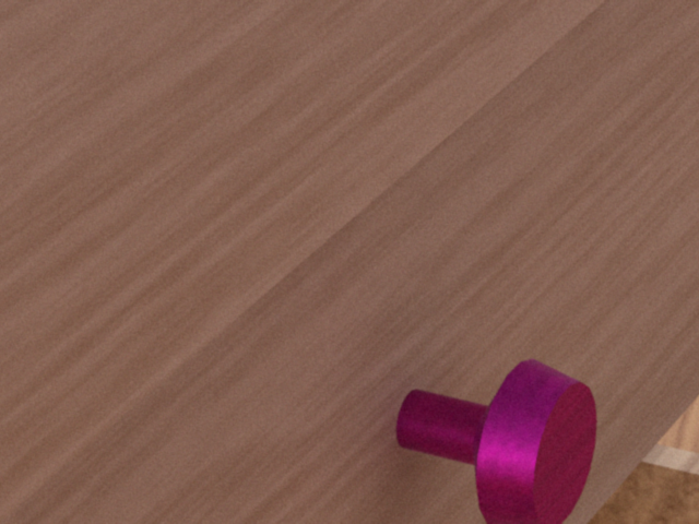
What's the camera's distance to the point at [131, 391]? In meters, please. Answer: Its depth is about 0.4 metres.
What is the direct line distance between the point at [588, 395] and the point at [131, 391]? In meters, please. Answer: 0.145 metres
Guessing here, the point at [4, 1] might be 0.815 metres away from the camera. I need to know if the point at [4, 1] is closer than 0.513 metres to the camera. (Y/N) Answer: Y
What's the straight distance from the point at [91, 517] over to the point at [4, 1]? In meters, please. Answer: Roughly 0.113 metres.
